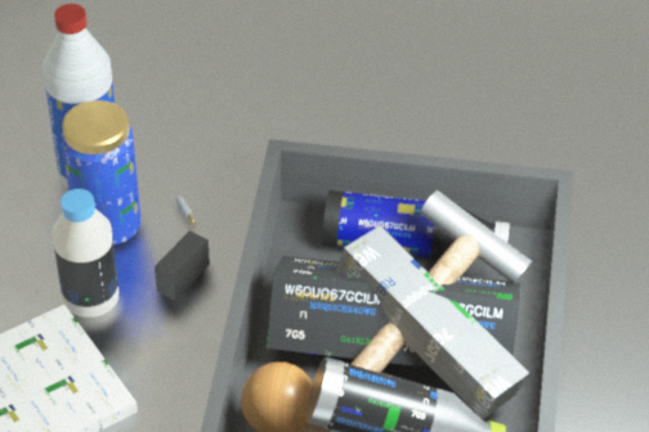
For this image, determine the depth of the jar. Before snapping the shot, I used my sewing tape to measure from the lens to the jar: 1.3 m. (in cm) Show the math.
Distance from the camera = 130.0 cm (your figure)
So the depth is 130.0 cm.
